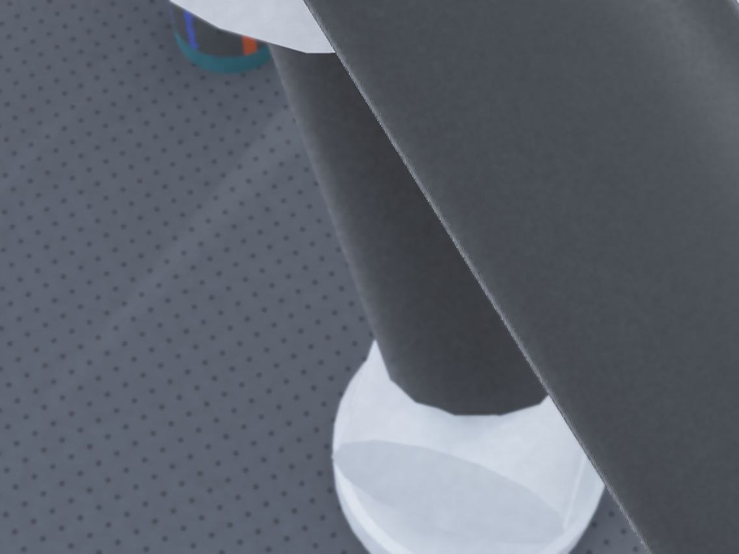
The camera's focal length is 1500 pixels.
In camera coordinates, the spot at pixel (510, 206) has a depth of 27 centimeters.
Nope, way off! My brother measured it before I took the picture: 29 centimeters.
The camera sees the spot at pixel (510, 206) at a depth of 29 centimeters.
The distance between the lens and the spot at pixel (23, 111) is 83 centimeters.
